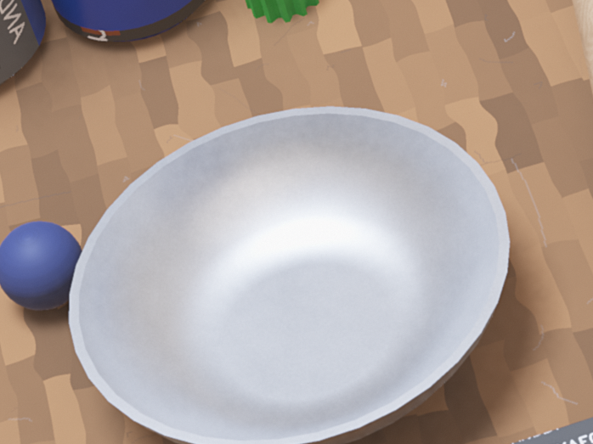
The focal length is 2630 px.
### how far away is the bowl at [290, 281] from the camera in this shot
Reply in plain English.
I'd say 82.2 cm.

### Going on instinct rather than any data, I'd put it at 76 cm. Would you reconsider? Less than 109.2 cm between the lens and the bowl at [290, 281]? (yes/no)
Yes.

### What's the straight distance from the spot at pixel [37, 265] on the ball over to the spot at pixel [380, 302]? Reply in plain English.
It's about 10.8 cm.

